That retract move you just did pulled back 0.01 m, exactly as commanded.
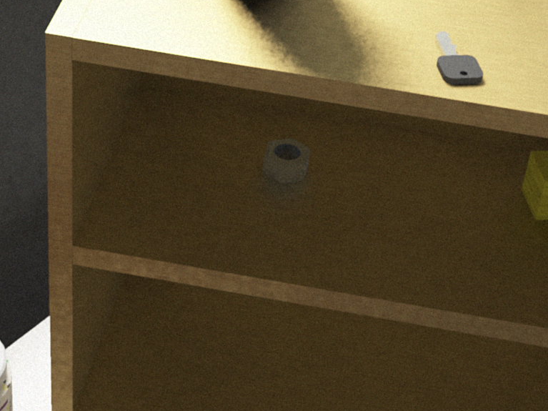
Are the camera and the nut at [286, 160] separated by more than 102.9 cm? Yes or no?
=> No
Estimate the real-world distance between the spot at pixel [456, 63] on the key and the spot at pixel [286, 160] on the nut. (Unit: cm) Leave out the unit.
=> 16.9
